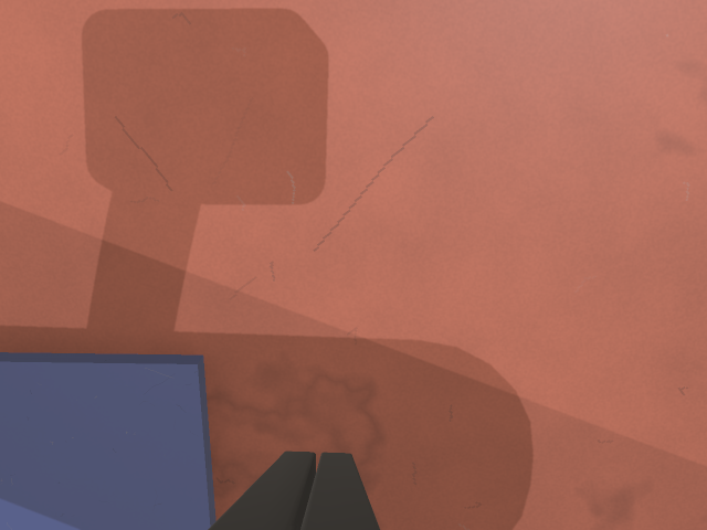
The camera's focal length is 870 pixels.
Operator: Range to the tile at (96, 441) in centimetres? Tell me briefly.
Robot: Somewhere near 21 cm.
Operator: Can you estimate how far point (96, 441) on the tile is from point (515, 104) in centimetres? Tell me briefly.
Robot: My estimate is 12.6 cm.
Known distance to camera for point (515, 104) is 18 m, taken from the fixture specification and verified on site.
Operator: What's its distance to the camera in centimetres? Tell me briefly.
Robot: That 18 m doesn't fit this picture. I'd estimate 18.3 cm.
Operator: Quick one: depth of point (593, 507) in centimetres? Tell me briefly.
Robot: The camera is 21 cm from point (593, 507).
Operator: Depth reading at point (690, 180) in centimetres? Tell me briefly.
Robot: The depth is 18.5 cm.
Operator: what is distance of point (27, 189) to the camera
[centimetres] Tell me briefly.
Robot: 19.8 cm.
